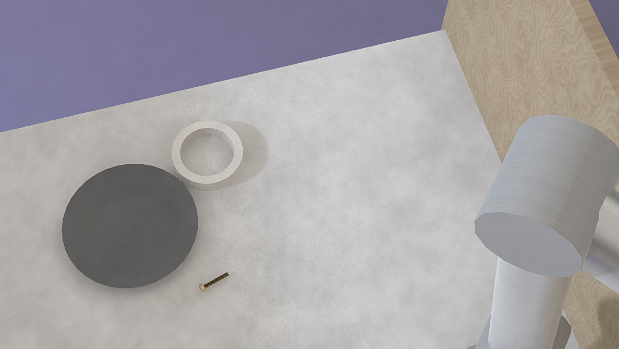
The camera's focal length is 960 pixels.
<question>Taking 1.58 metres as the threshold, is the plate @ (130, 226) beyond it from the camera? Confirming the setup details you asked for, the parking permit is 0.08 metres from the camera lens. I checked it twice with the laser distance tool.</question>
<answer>no</answer>
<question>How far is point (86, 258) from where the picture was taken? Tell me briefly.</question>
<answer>1.28 metres or so.</answer>
